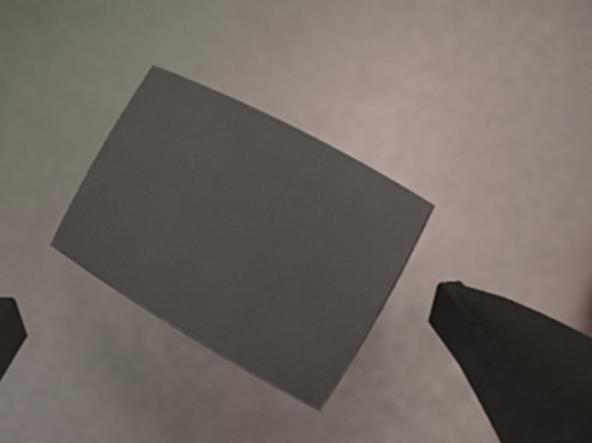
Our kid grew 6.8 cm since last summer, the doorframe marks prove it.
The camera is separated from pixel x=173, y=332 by 11.6 cm.
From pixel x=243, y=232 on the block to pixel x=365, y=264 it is 2.3 cm.
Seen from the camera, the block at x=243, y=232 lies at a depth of 7.1 cm.
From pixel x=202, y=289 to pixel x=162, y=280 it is 0.8 cm.
